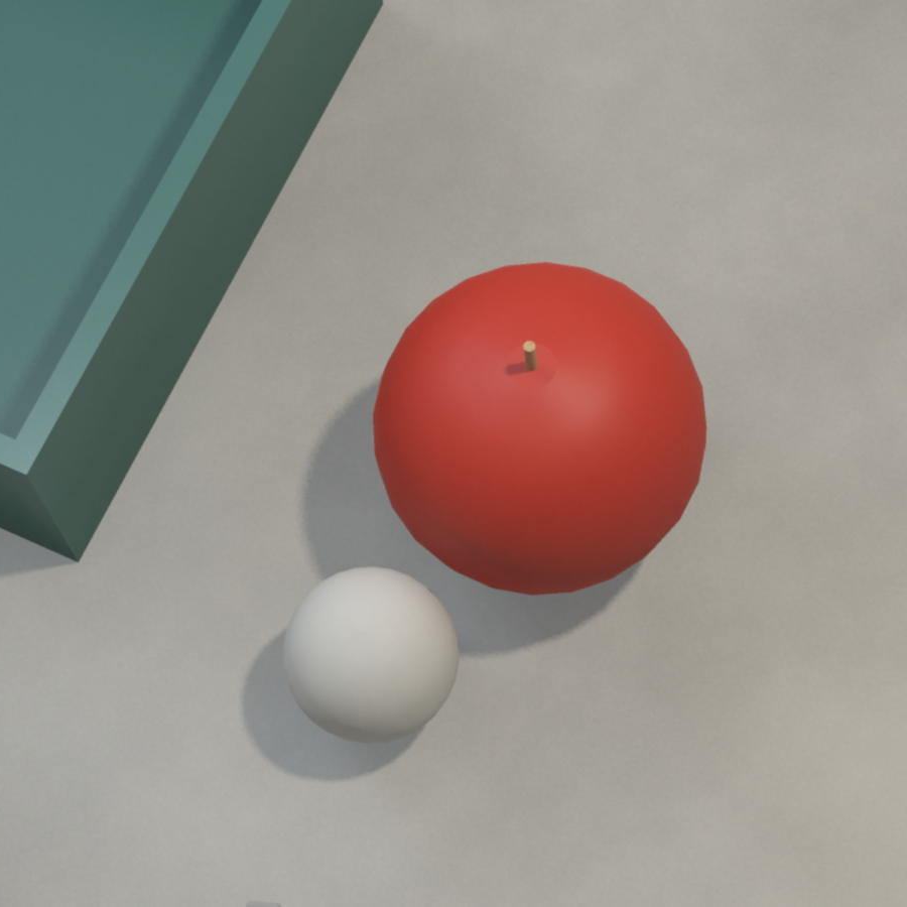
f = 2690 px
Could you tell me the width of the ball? Measured across, the ball comes to 0.039 m.
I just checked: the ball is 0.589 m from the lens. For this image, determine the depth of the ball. The depth of the ball is 0.589 m.
